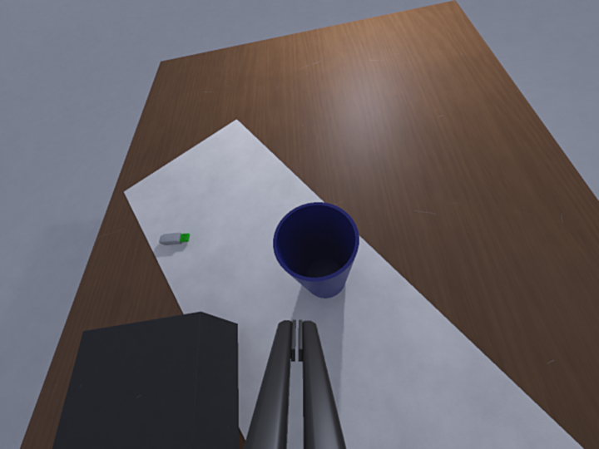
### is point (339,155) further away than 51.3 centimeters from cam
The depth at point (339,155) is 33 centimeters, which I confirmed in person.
no

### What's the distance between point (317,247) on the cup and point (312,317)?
From point (317,247) on the cup to point (312,317) it is 6.6 centimeters.

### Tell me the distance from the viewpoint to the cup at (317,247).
The cup at (317,247) is at a depth of 24.3 centimeters.

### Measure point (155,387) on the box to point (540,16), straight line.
From point (155,387) on the box to point (540,16) it is 191.4 centimeters.

